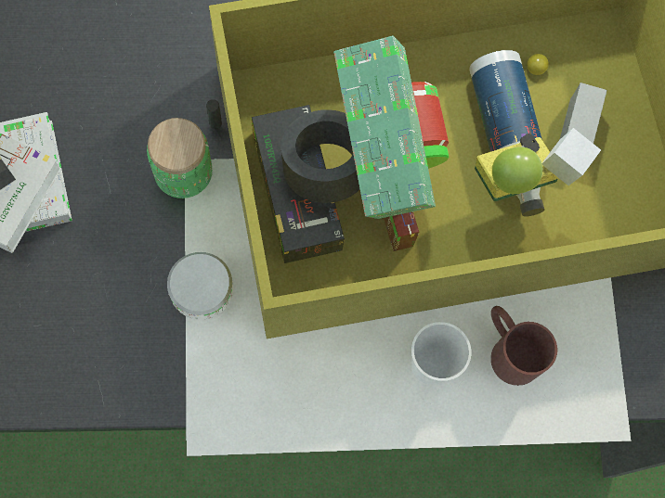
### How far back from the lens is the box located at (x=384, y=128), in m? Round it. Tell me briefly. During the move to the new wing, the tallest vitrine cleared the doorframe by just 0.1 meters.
Approximately 1.2 meters.

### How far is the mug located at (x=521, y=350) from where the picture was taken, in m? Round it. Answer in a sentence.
The camera is 1.4 meters from the mug located at (x=521, y=350).

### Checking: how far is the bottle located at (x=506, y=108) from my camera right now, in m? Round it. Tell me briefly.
Roughly 1.4 meters.

